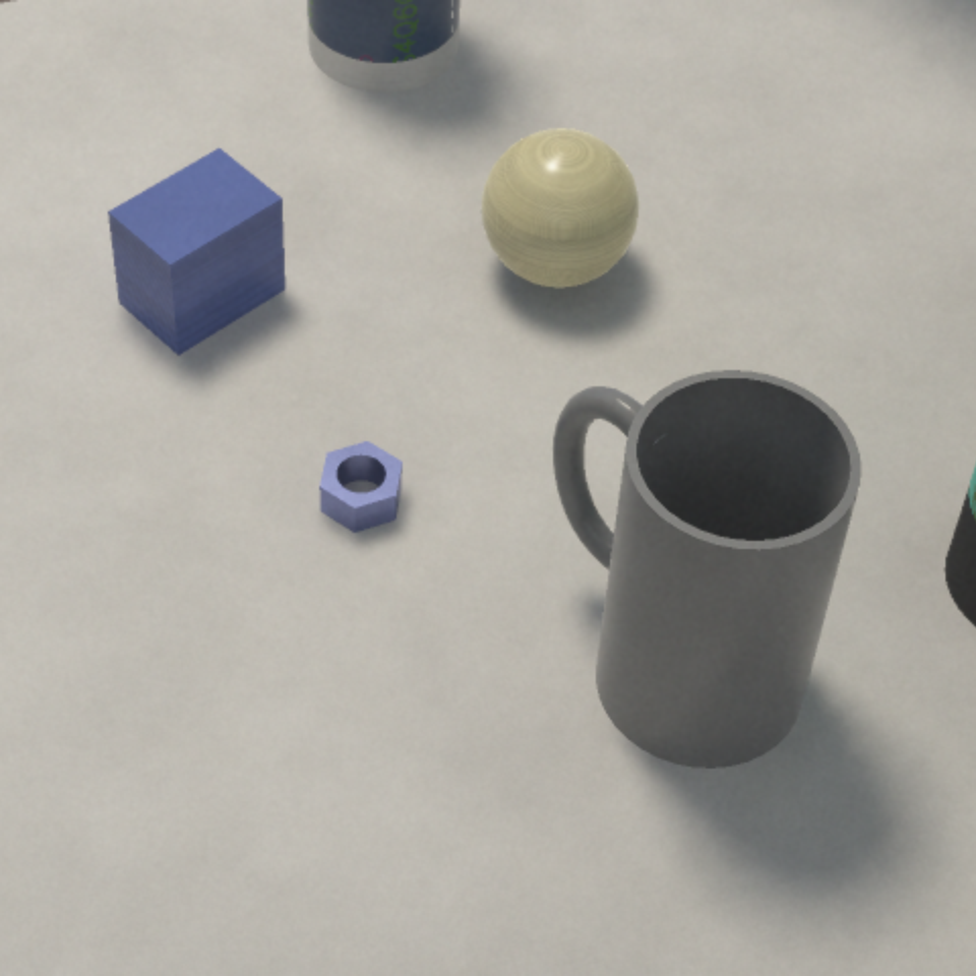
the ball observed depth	79.7 cm.
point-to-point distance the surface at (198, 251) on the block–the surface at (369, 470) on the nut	9.6 cm.
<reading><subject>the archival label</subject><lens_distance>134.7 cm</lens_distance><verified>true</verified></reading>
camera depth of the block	78.7 cm.
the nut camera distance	77.5 cm.
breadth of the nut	2.7 cm.
